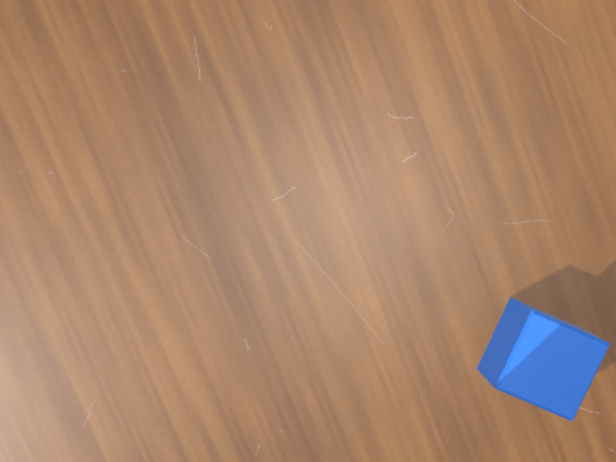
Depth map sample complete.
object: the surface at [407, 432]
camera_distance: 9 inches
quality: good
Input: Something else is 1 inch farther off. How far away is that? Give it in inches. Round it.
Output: 10 inches.
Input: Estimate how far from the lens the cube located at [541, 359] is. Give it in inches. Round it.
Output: 8 inches.
